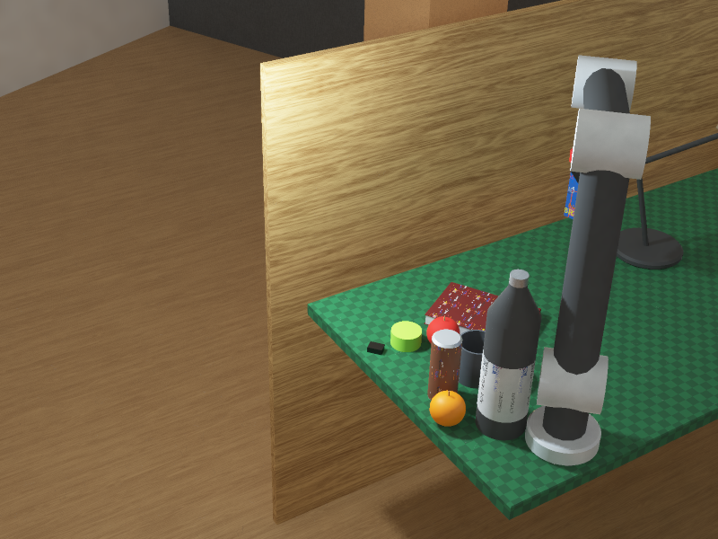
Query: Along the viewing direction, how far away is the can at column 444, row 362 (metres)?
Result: 1.8 m
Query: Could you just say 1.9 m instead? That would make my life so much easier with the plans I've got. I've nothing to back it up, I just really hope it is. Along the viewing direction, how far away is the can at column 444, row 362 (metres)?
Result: 1.8 m
